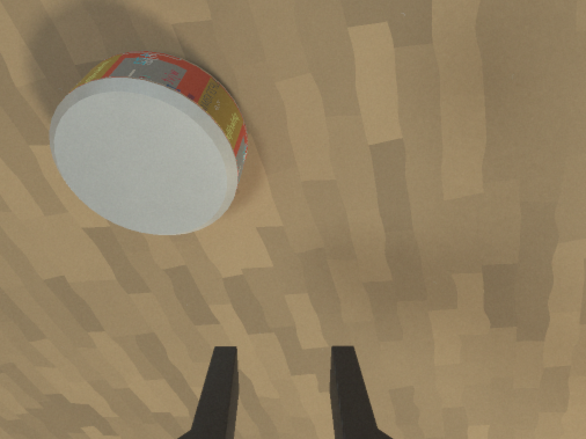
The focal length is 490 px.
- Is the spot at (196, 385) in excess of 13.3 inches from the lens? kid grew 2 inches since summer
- Yes
